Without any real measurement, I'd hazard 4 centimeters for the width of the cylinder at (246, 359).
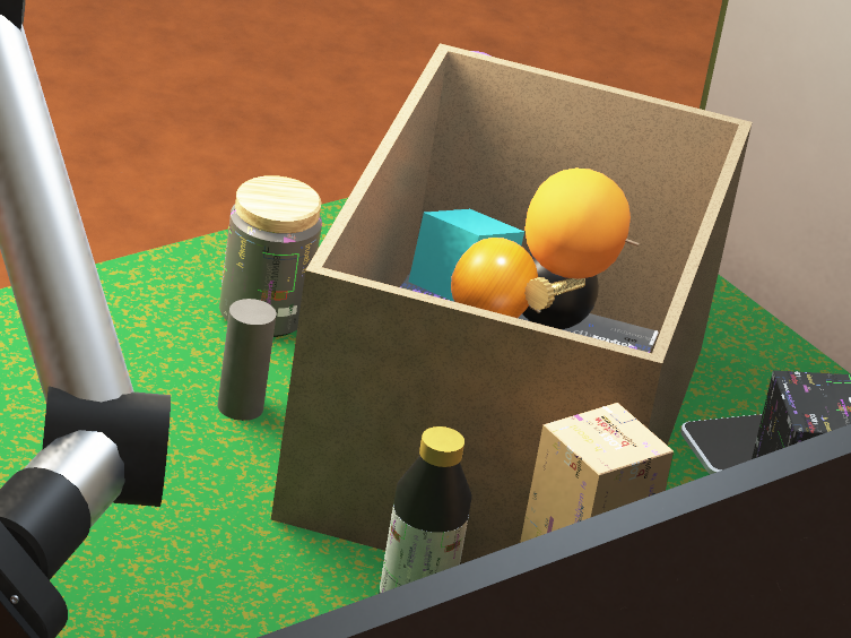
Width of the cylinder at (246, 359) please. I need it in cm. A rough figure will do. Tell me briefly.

For the cylinder at (246, 359), the width is 3 centimeters.

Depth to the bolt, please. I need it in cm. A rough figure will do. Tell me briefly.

Measured from the camera, the bolt is 233 centimeters away.

